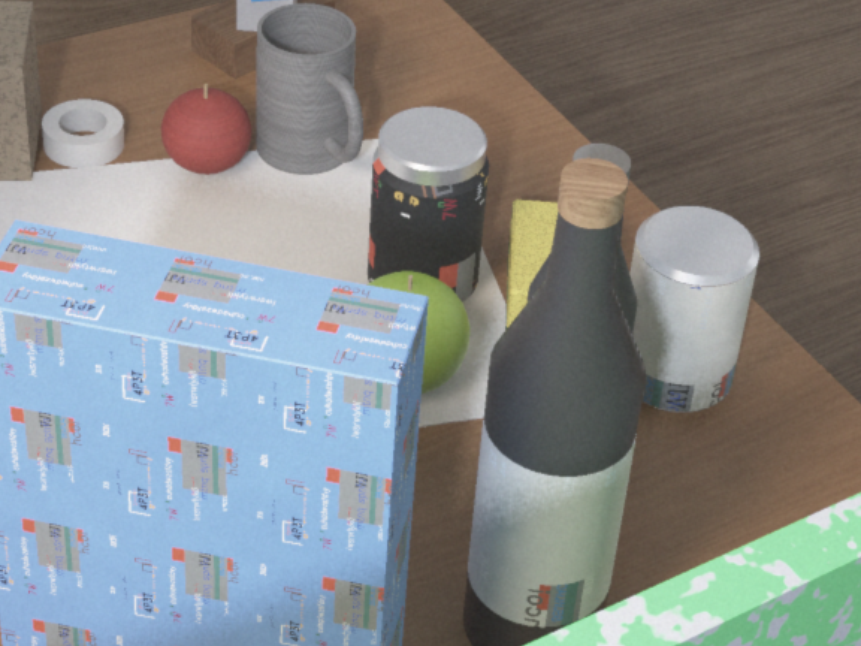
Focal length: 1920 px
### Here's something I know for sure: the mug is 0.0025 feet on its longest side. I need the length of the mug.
About 0.4 feet, going by the photo. Is 0.0025 feet a typo?

